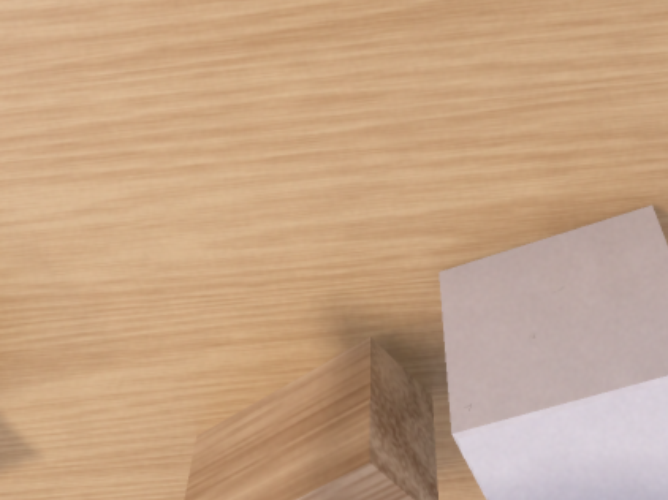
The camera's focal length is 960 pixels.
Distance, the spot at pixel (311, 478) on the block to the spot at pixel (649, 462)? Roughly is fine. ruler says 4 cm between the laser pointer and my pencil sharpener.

The straight-line distance between the spot at pixel (311, 478) on the block and the spot at pixel (649, 462) is 6 cm.

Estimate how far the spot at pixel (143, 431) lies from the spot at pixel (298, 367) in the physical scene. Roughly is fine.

The segment joining the spot at pixel (298, 367) and the spot at pixel (143, 431) has a length of 4 cm.

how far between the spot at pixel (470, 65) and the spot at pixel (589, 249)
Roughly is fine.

Taking depth into account, the spot at pixel (470, 65) and the spot at pixel (589, 249) are 4 cm apart.

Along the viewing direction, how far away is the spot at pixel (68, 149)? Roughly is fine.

The depth of the spot at pixel (68, 149) is 18 cm.

